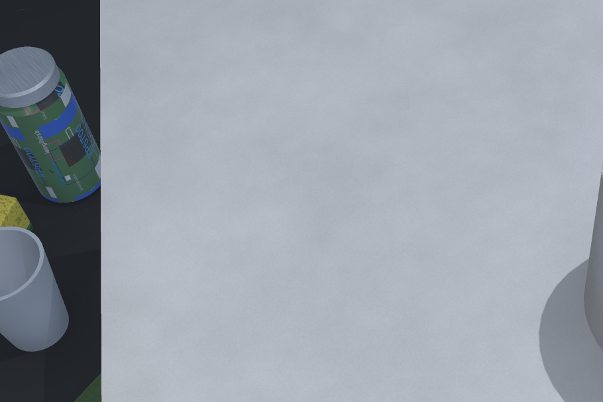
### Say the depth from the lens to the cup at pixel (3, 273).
764 mm

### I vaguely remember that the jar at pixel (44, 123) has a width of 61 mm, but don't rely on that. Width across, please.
59 mm

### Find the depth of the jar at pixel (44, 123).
778 mm

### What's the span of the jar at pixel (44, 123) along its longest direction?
135 mm

